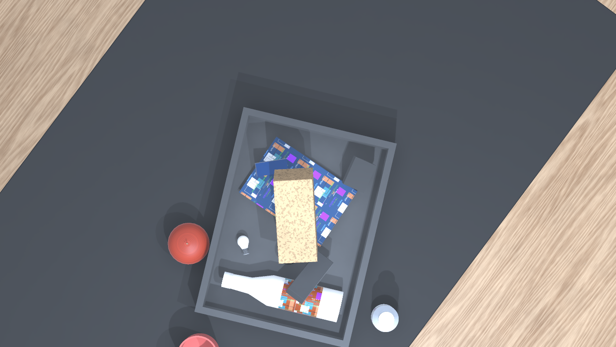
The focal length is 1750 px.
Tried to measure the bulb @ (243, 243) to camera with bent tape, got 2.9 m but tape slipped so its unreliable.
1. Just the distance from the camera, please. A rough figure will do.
Depth: 3.4 m.
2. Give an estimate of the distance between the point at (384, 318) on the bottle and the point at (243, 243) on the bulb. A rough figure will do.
roughly 0.3 m
